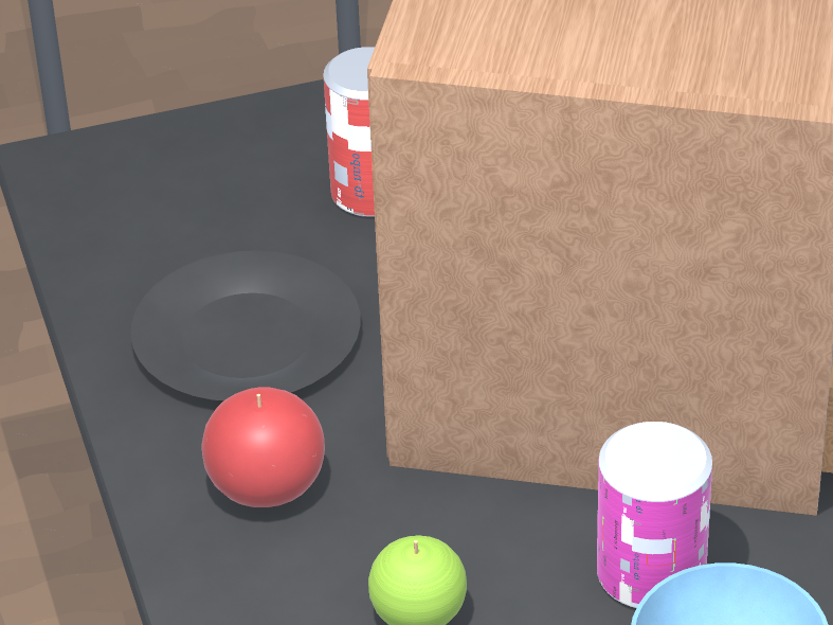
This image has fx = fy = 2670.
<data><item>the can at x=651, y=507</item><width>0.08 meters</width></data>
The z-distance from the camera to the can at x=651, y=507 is 1.91 meters.
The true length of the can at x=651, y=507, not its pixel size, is 0.12 meters.
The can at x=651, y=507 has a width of 0.08 meters.
